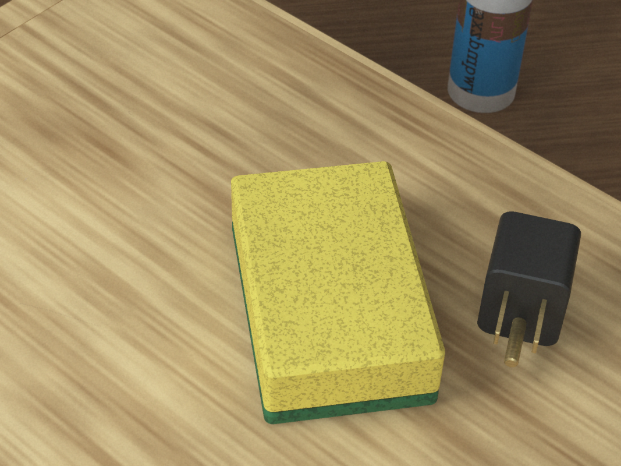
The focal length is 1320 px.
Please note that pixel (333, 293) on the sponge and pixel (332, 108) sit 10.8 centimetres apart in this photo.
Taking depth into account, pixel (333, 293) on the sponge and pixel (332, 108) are 10.8 centimetres apart.
